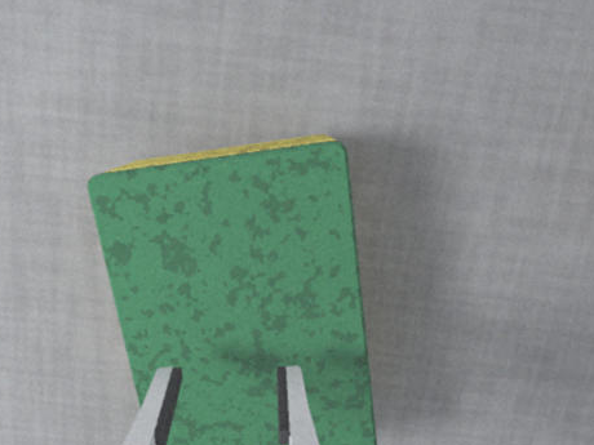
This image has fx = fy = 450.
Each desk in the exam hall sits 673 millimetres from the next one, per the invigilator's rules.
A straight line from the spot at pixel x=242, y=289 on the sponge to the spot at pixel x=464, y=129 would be 93 millimetres long.
